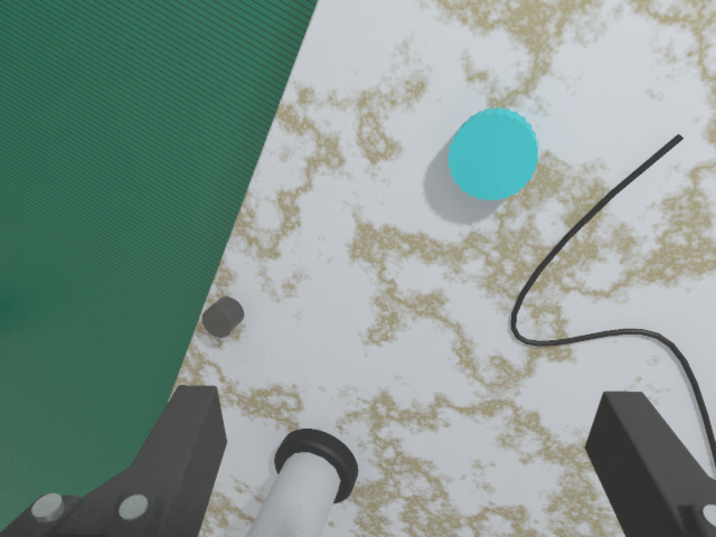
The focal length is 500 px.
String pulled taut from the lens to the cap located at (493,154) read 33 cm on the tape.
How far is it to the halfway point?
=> 16.5 cm.
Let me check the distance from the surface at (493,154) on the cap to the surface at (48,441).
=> 234.4 cm.
